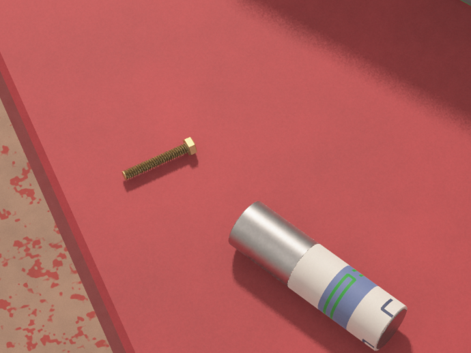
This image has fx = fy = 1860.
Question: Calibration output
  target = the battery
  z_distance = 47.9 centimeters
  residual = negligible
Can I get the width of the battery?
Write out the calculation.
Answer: Distance from the camera = 47.9 cm (your figure)
Edges: (301, 296), (332, 253)
Size in the image = sqrt((332 - 301)^2 + (296 - 253)^2) = 53 px
Actual size = distance from the camera * size in the image / focal length = 47.9 * 53 / 1860 = 1.4 cm
